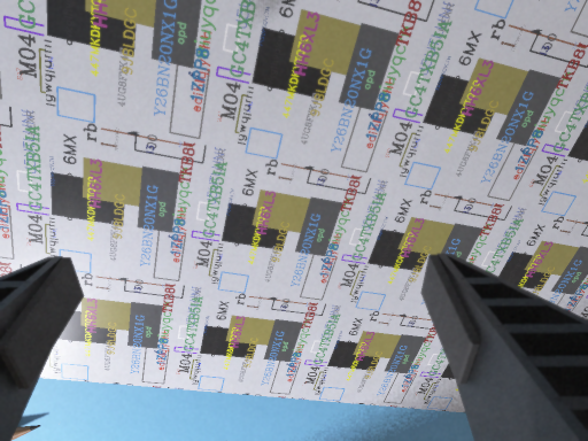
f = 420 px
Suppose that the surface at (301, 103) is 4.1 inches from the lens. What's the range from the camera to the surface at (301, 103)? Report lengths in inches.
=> 4.1 inches.
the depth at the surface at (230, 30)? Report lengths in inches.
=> ~3.7 inches.
